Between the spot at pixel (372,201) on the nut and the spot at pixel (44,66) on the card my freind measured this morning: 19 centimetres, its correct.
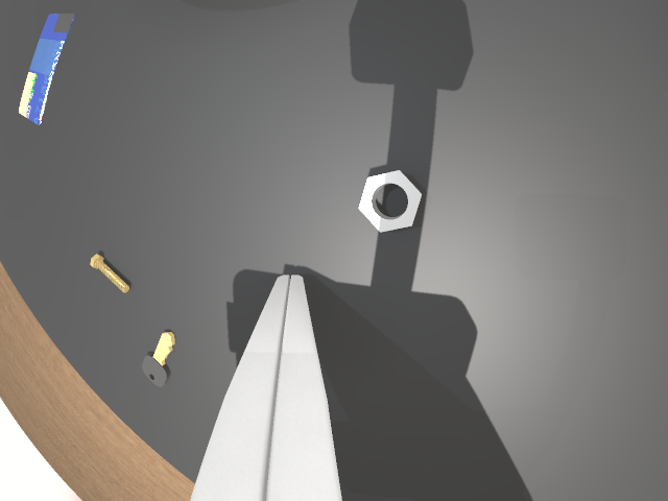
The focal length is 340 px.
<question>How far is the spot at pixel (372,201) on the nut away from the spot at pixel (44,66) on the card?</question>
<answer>19 centimetres.</answer>
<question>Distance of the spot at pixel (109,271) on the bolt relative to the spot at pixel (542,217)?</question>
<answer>15.1 centimetres.</answer>
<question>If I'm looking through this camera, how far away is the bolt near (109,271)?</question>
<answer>11.6 centimetres.</answer>
